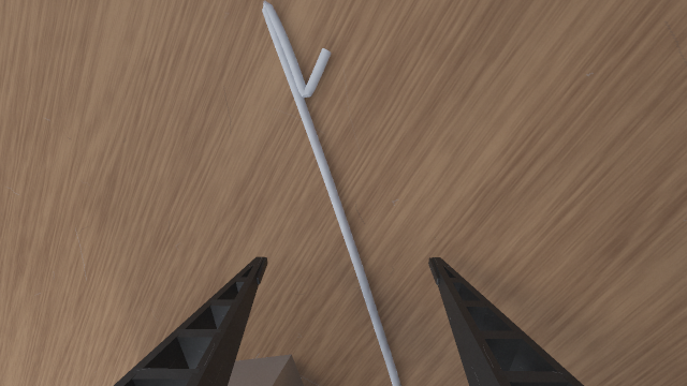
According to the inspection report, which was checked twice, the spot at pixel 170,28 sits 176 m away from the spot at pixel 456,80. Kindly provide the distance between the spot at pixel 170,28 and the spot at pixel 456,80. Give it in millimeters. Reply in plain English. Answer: I think there's been a mix-up: it looks like 176 millimeters, not 176 m.
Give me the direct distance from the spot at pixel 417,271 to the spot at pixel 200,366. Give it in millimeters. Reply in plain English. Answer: Roughly 118 millimeters in a straight line.
